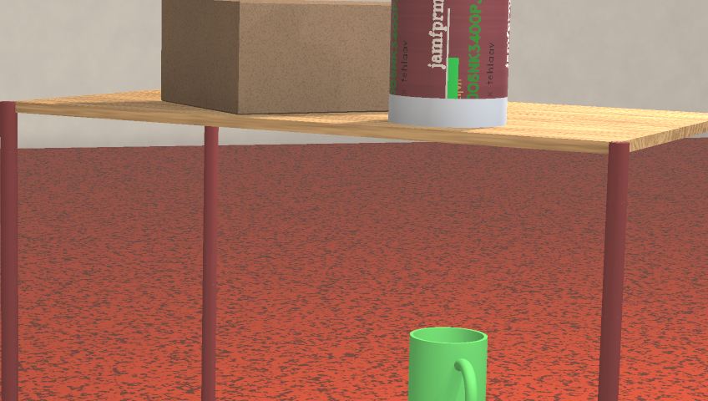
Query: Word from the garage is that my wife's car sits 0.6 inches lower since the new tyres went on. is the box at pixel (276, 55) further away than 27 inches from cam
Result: yes
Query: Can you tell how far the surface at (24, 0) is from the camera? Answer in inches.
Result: approximately 144.2 inches
